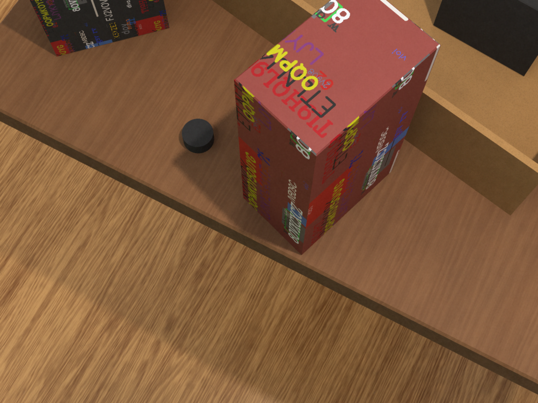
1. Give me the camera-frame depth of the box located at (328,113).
About 40.4 centimetres.
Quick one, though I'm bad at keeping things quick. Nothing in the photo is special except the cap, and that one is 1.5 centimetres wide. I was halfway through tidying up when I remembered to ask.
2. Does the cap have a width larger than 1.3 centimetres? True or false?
True.
